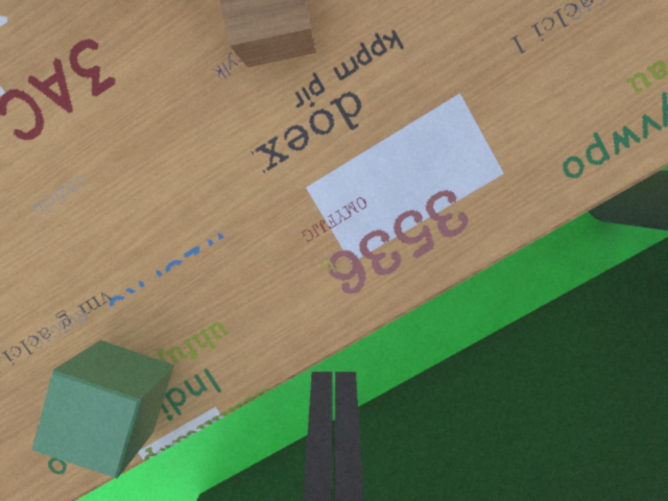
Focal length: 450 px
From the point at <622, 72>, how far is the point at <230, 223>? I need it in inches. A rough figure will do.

7

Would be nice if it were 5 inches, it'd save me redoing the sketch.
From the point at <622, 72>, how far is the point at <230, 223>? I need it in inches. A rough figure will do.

7

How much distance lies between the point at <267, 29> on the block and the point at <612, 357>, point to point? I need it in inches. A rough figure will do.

25

